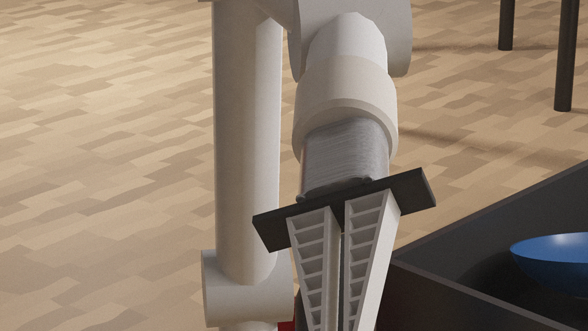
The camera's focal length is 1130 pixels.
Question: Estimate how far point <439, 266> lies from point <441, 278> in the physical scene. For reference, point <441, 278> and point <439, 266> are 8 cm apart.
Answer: 8 cm.

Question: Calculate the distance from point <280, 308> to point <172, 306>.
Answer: 31.4 cm.

